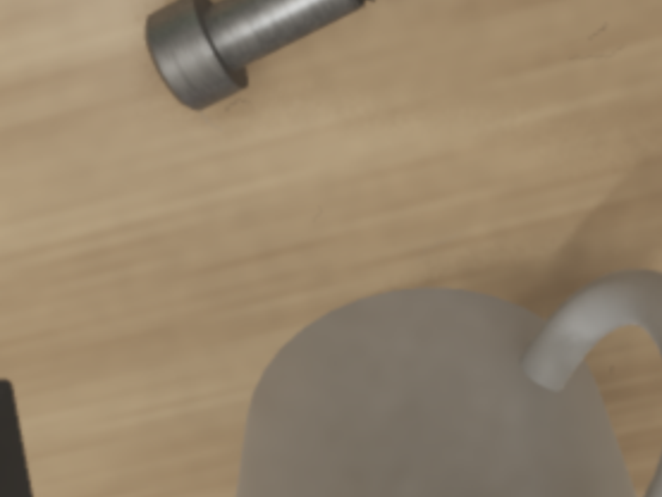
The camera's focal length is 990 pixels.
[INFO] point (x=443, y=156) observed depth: 19.4 cm
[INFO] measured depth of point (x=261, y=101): 18.9 cm
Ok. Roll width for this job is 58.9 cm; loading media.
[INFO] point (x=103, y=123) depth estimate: 19.2 cm
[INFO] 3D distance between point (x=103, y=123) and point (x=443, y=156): 6.6 cm
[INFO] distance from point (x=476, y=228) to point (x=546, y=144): 2.2 cm
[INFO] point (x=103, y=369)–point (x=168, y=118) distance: 6.3 cm
